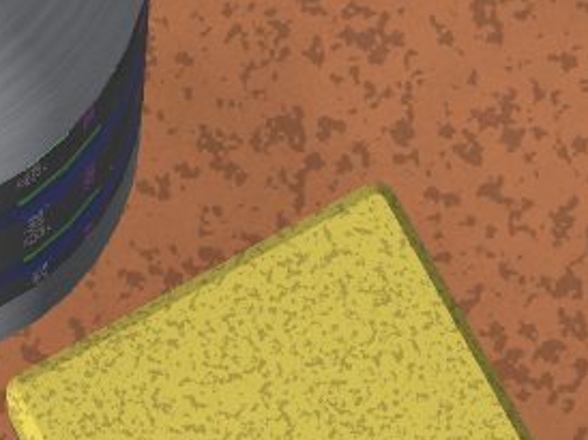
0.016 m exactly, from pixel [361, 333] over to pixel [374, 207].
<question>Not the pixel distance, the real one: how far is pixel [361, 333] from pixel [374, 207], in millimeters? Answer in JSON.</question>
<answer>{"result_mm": 16}</answer>
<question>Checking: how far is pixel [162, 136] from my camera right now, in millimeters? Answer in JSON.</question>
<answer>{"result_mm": 642}</answer>
